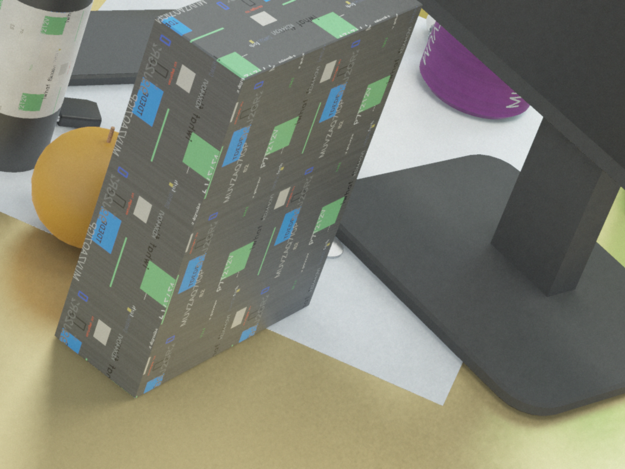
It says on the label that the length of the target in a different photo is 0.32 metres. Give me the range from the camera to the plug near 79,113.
Maybe 1.74 metres.

